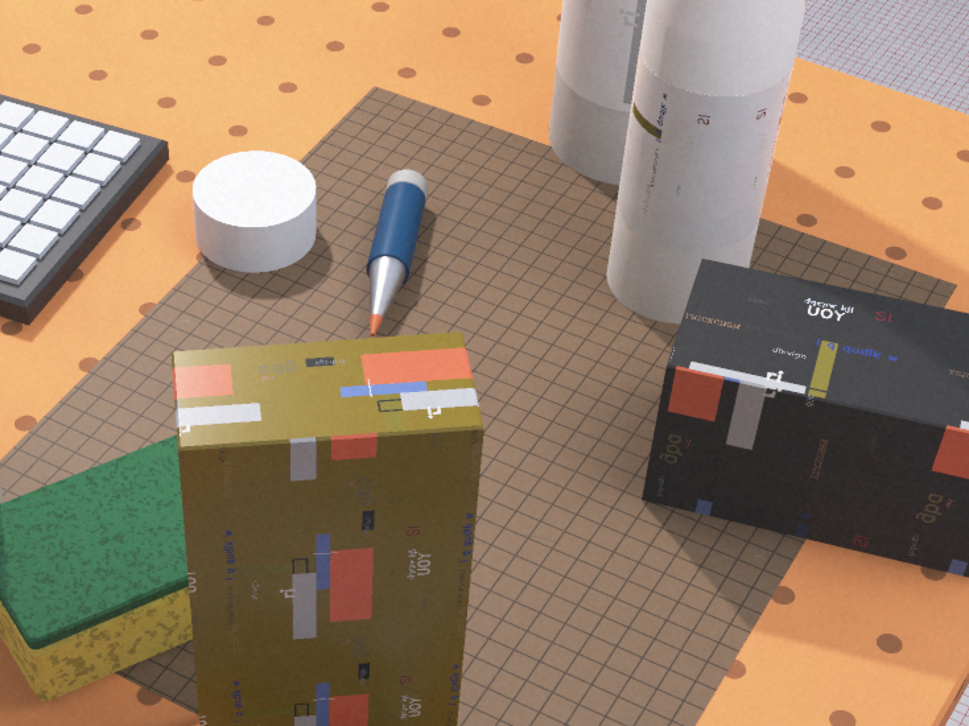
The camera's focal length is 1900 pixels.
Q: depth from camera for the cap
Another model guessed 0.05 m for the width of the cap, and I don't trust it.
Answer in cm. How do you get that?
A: True span ~ 5.3 cm
Edge pixels: (194, 211), (314, 211)
Span in pixels = 314 - 194 = 120 px
Distance = focal length * true span / span in pixels = 1900 * 5.3 / 120 = 83.9 cm
